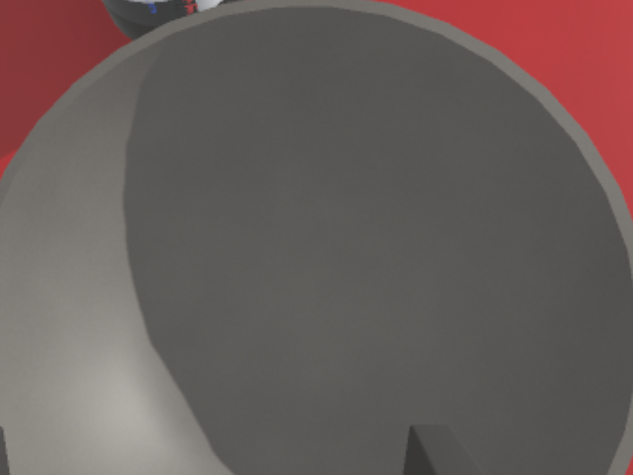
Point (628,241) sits 0.15 meters from the camera.
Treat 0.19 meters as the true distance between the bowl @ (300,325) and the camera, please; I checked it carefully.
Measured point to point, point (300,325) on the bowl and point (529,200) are 0.07 meters apart.
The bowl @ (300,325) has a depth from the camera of 0.19 meters.
